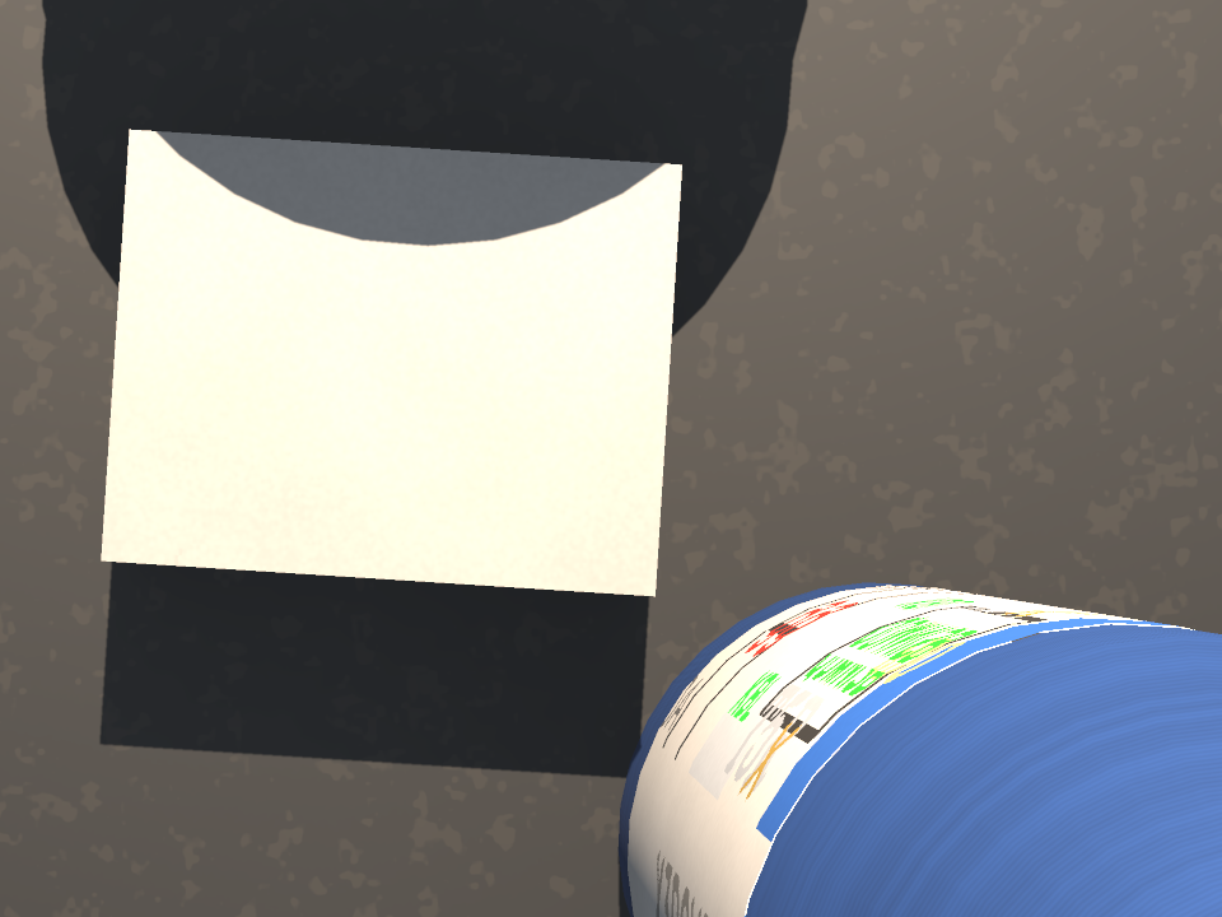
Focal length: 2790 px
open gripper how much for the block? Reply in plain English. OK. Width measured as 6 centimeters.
The stated value is 6 centimeters.
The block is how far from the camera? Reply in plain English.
Depth: 30.3 centimeters.
